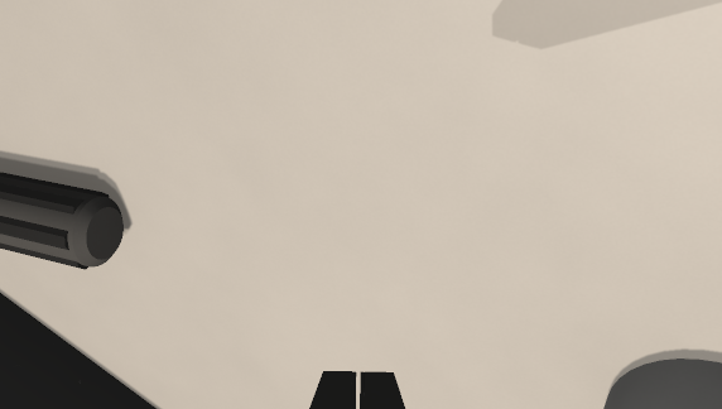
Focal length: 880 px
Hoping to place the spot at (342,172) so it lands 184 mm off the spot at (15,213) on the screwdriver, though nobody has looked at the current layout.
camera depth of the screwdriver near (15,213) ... 289 mm
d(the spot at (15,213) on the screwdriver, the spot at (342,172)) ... 120 mm
